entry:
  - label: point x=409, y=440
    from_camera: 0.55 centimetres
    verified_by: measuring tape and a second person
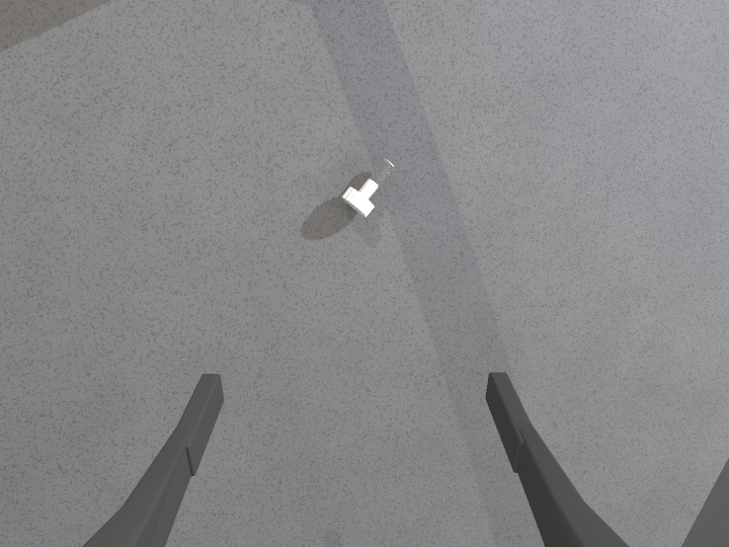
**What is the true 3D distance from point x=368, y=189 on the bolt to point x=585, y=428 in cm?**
Roughly 24.8 centimetres.

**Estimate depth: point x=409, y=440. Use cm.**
That 0.55 centimetres doesn't fit this picture. I'd estimate 32.8 centimetres.

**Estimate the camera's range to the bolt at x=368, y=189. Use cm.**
About 28 centimetres.

